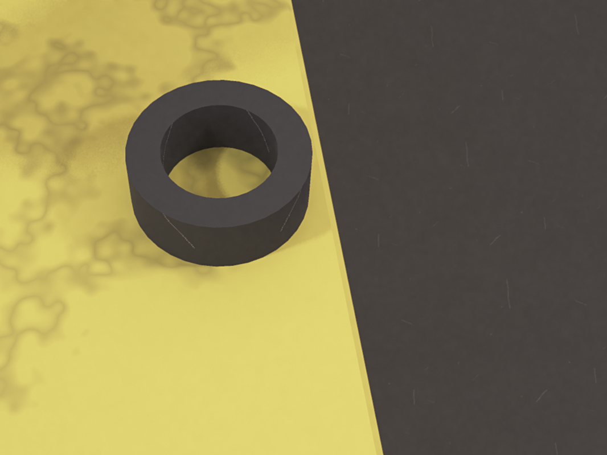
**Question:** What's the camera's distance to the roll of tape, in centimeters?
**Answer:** around 31.2 centimeters

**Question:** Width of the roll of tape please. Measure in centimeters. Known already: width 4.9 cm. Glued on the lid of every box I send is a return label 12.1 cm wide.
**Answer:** 4.9 centimeters

